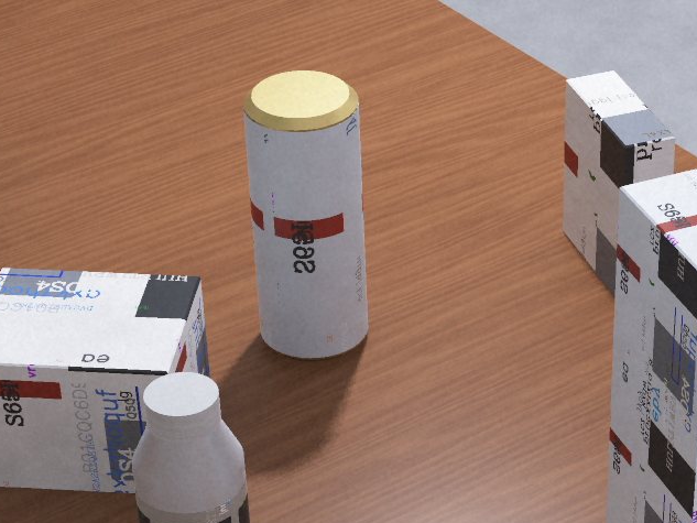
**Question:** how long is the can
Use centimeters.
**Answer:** 14 centimetres

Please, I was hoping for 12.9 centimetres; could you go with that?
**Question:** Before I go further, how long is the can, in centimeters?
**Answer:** 14 centimetres

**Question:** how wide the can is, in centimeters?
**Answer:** 5.1 centimetres

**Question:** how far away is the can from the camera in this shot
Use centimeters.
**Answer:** 105.1 centimetres

